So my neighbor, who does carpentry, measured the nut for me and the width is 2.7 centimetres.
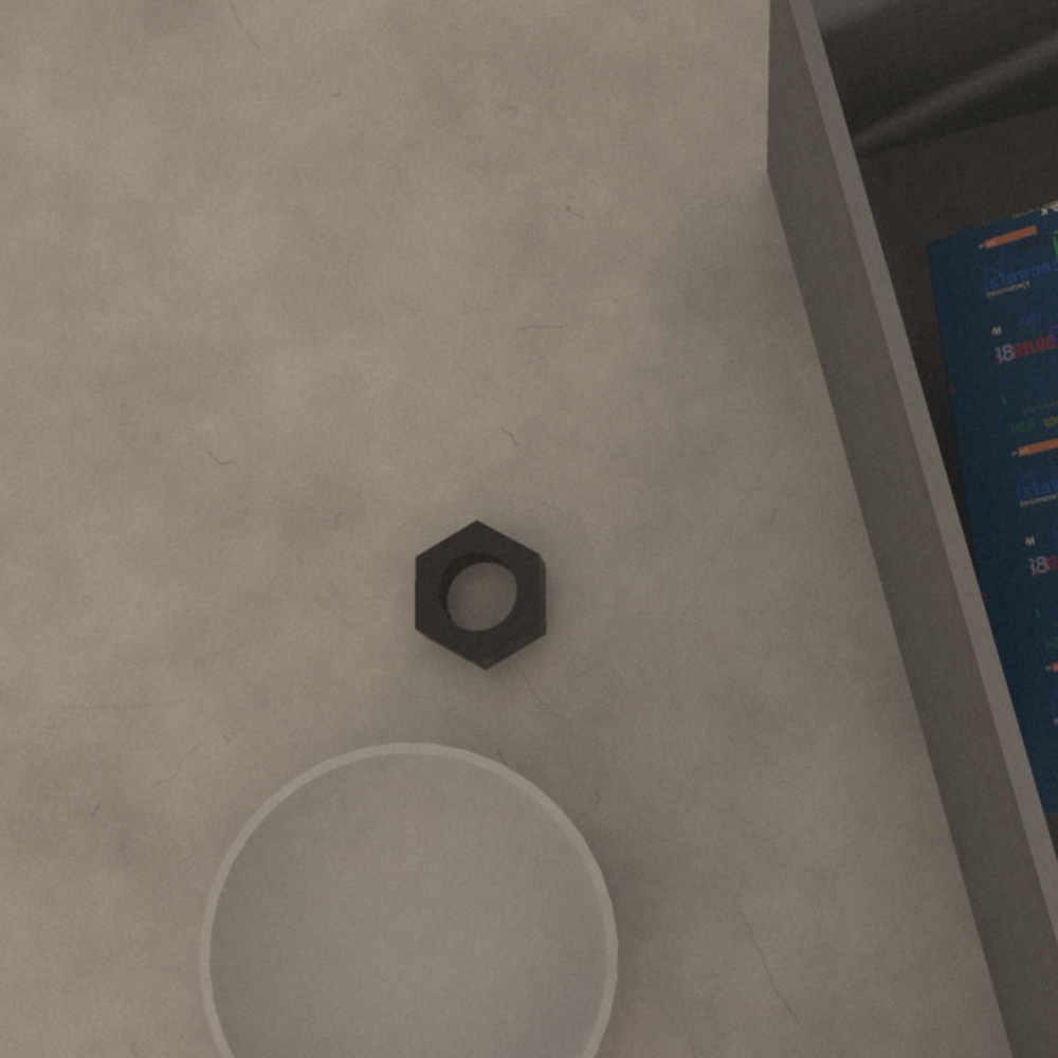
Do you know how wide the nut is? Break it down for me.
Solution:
Physical size = 2.7 cm (your figure)
So the width is 2.7 cm.
